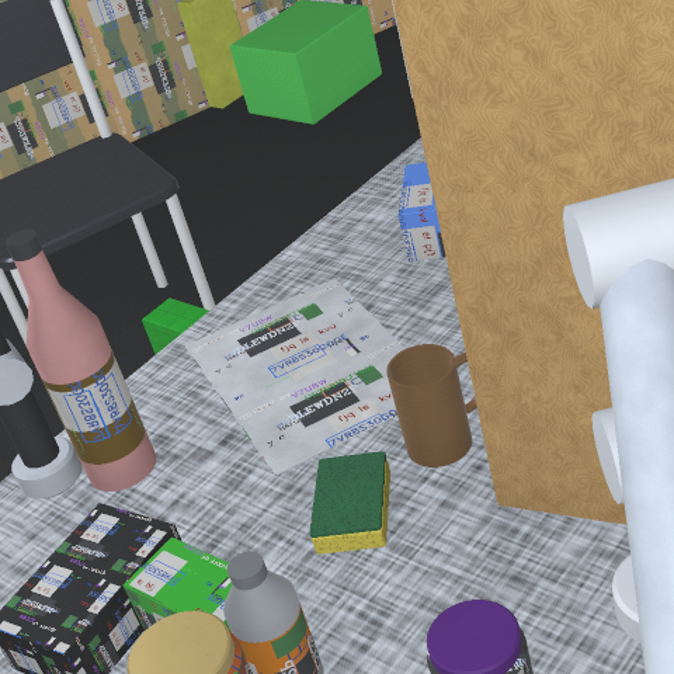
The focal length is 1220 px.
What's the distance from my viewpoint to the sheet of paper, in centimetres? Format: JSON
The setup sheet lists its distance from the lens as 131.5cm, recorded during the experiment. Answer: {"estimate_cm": 131.5}
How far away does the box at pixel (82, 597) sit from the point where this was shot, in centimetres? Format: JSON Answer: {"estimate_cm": 102.6}
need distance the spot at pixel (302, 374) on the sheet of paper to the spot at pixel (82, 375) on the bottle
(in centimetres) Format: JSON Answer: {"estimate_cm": 26}
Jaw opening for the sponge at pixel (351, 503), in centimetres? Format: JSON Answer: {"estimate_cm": 6.9}
